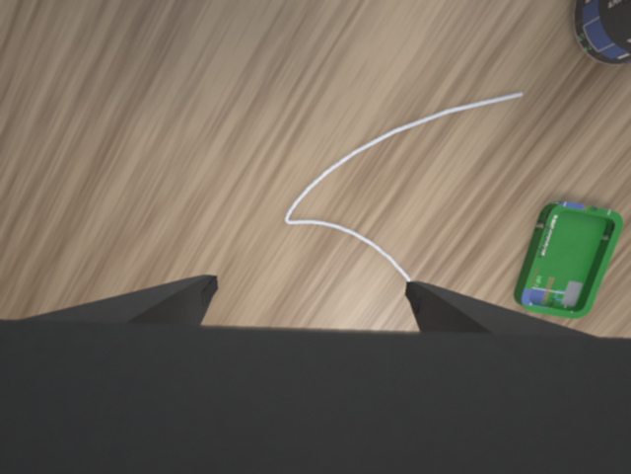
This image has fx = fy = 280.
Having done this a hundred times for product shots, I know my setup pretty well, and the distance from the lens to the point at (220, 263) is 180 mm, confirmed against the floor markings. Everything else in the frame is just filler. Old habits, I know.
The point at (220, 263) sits 180 mm from the camera.
